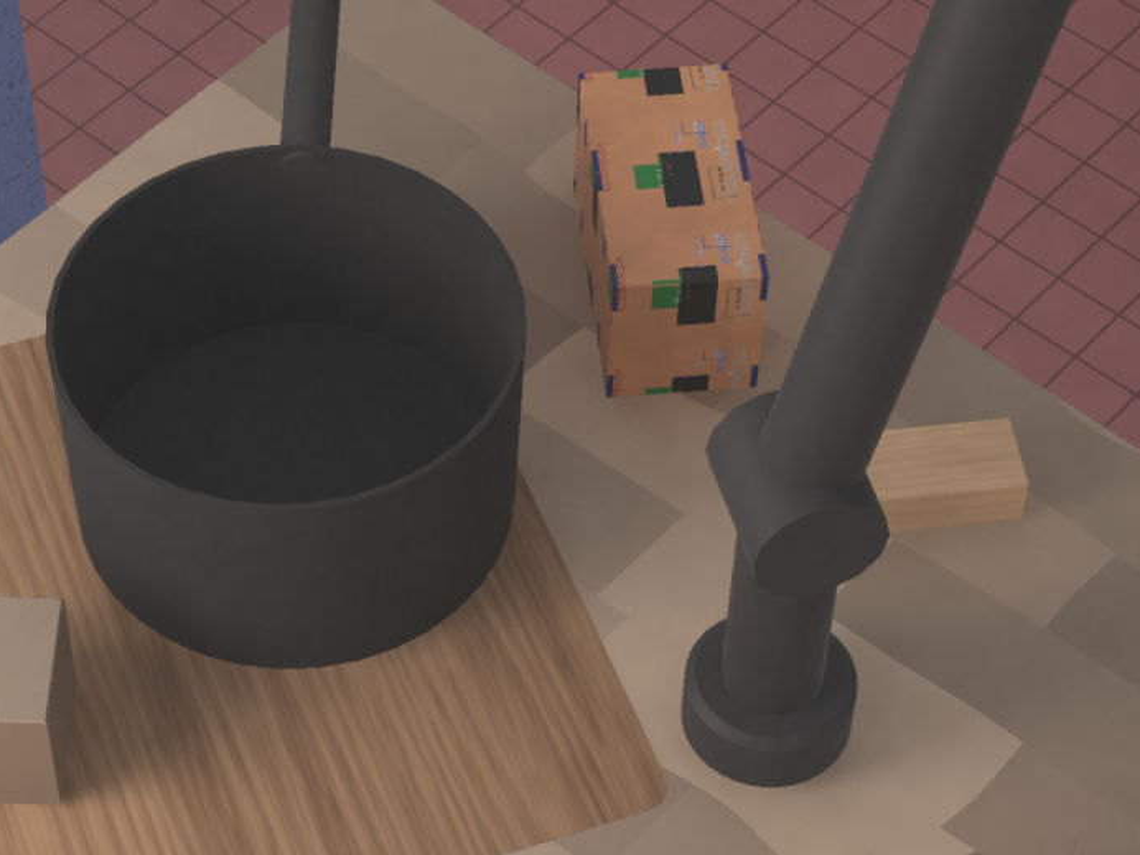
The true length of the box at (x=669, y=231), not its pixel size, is 0.15 m.
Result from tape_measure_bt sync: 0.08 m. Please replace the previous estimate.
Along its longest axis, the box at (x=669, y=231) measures 0.08 m.
